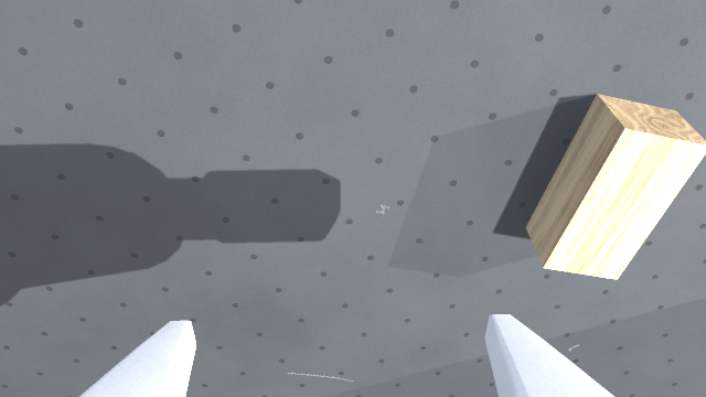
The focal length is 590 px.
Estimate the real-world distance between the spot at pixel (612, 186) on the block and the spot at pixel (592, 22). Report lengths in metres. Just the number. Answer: 0.04
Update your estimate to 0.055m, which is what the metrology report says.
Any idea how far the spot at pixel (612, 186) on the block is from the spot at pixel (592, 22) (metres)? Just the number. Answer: 0.055
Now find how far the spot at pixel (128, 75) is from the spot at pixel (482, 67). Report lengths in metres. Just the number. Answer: 0.118
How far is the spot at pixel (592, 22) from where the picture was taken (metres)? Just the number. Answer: 0.189
